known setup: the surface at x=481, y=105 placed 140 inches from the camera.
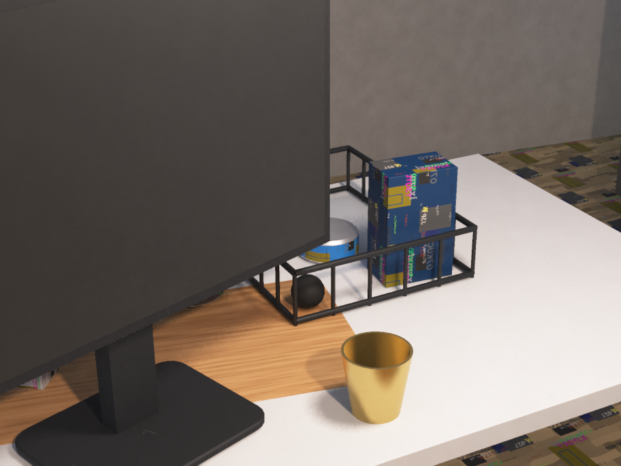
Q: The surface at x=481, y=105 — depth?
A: 140 inches.
